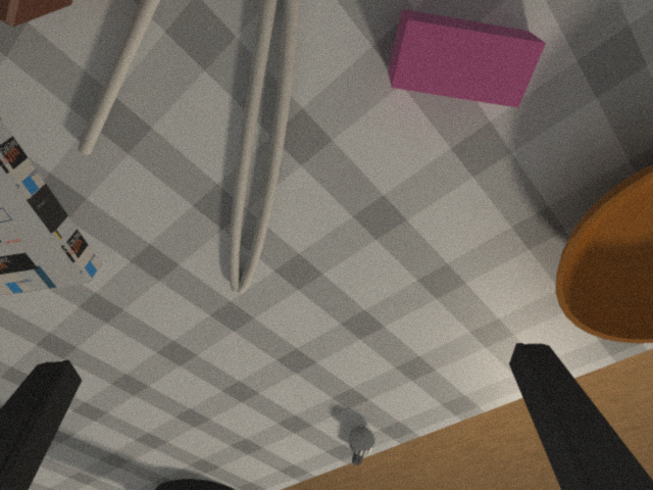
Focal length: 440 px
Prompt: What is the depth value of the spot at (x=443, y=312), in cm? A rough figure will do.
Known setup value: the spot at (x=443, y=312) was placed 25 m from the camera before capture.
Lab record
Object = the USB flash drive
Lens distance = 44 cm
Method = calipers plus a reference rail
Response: It looks closer to 25 cm, so I'd double-check that 25 m.

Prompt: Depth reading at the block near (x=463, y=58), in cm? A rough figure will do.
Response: Estimated at 15 cm.

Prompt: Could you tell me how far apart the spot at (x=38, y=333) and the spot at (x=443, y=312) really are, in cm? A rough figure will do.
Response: That's roughly 25 cm.

